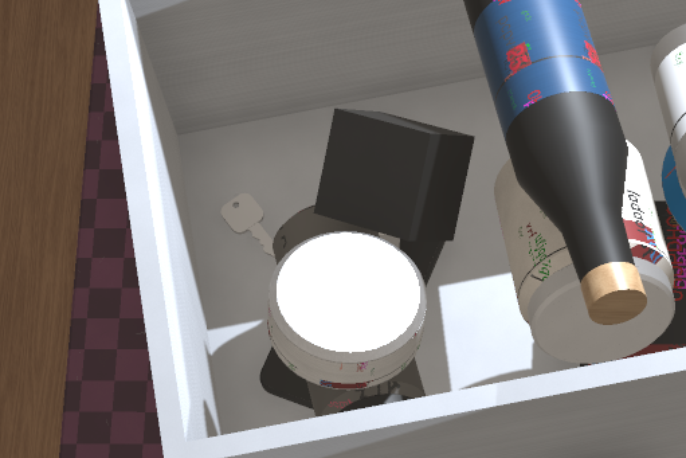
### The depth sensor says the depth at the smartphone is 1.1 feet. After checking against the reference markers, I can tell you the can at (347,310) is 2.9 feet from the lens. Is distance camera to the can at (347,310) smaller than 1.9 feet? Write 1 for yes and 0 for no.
0

